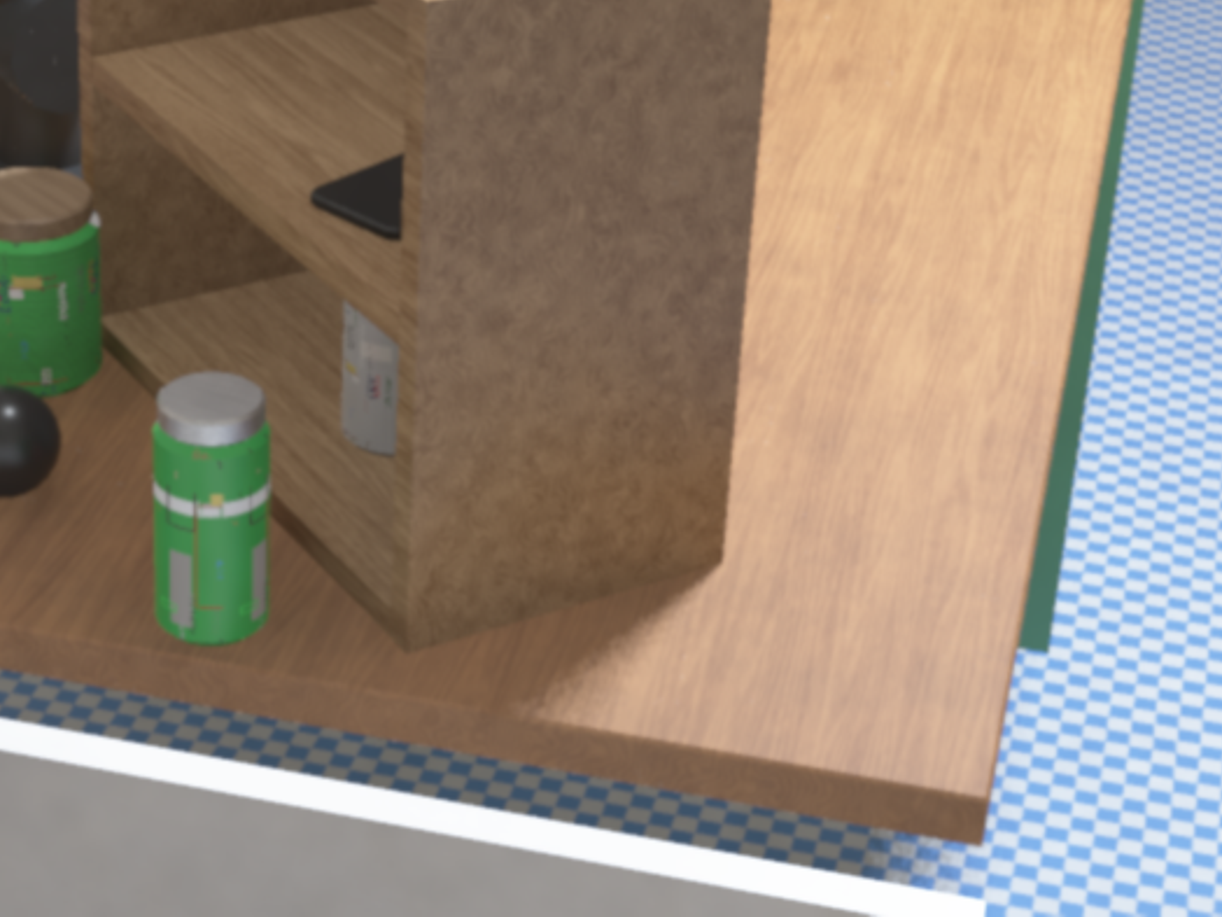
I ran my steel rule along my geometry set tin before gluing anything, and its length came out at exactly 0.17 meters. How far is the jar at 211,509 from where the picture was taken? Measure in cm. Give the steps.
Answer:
Actual size ~ 14.3 cm
Endpoints: (211, 374), (211, 645)
Size in the image = 645 - 374 = 271 px
Focal length ~ 3120 px
Depth = focal length * actual size / size in the image = 3120 * 14.3 / 271 = 164.6 cm
